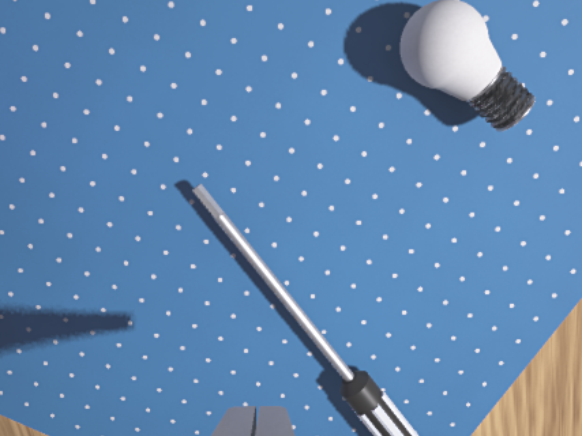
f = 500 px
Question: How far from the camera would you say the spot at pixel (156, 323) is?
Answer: 153 millimeters.

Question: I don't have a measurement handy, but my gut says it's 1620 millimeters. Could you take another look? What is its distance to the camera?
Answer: 153 millimeters.

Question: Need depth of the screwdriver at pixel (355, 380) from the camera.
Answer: 147 millimeters.

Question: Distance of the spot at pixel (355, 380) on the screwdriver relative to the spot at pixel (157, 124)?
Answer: 93 millimeters.

